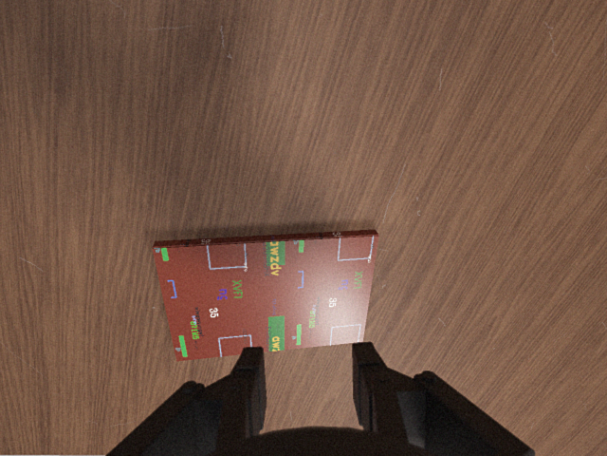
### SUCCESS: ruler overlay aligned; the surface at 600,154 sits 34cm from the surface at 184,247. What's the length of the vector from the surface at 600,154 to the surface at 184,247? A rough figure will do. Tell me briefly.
It's 34cm.

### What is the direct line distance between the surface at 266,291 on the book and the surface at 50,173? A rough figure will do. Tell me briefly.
I get 17cm.

